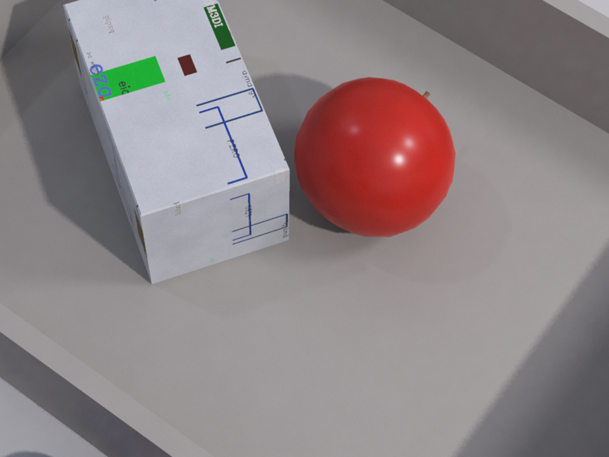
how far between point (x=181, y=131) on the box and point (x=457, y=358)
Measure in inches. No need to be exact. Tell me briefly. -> Roughly 7 in.
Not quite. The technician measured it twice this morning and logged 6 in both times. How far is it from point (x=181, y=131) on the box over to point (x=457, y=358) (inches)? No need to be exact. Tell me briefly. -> It's 6 in, as stated.
